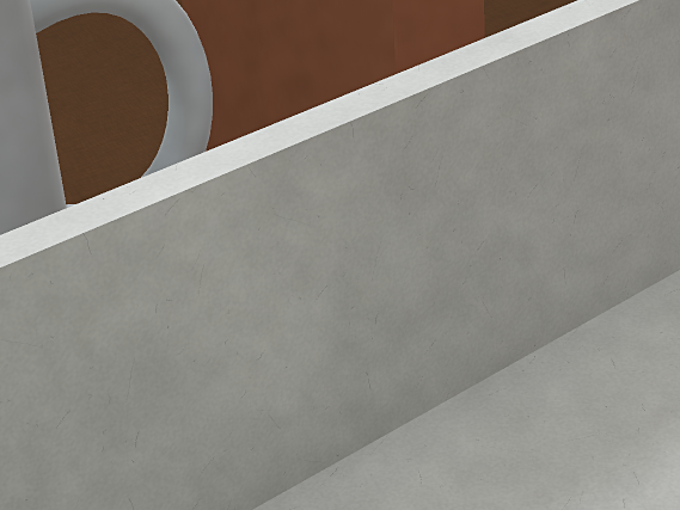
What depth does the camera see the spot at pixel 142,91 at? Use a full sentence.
The depth of the spot at pixel 142,91 is 252.6 cm.
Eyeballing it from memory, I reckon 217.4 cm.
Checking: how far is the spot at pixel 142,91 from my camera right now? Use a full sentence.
The distance between the lens and the spot at pixel 142,91 is 252.6 cm.
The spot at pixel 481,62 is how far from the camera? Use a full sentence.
Along the camera's viewing axis, the spot at pixel 481,62 is 29.2 cm out.
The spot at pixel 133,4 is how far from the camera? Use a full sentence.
Relative to the camera, the spot at pixel 133,4 sits at a depth of 32.8 cm.
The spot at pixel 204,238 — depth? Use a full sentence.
The spot at pixel 204,238 has a depth from the camera of 26.3 cm.
